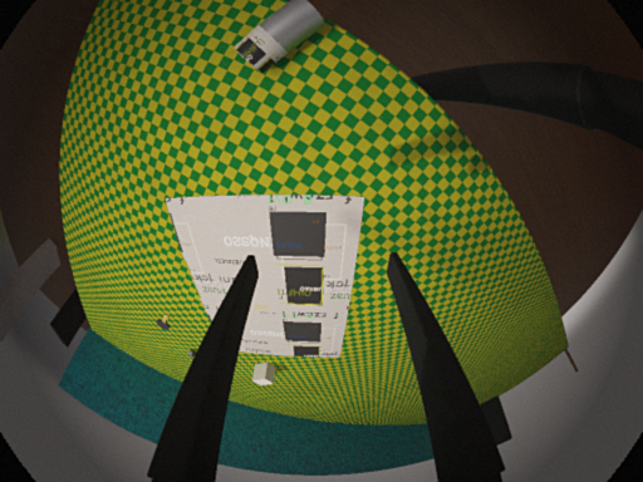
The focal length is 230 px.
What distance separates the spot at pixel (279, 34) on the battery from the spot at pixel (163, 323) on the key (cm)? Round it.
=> 45
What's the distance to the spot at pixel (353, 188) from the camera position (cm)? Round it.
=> 21
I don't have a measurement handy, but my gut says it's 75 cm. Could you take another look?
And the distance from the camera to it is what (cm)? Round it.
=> 21
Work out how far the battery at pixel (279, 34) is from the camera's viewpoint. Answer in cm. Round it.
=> 11
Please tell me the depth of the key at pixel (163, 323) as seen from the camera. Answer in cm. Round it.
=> 34
